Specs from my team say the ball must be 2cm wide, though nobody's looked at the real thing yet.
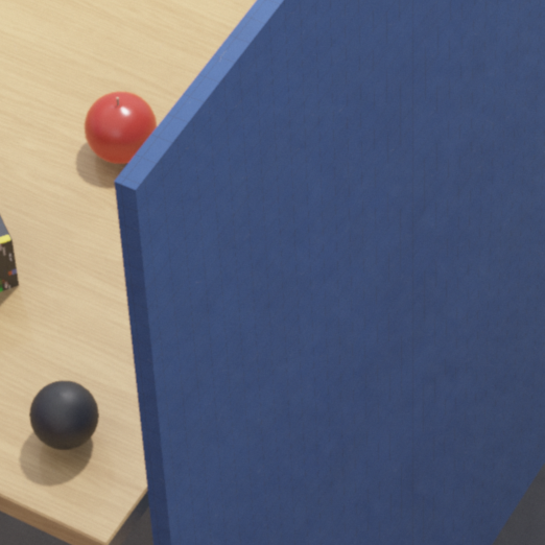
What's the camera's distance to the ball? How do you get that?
Real size ≈ 6.6 cm
Edge pixels: (29, 415), (98, 415)
Apparent size = 98 - 29 = 69 px
Focal length ≈ 3190 px
Distance = focal length * real size / apparent size = 3190 * 6.6 / 69 = 305.1 cm
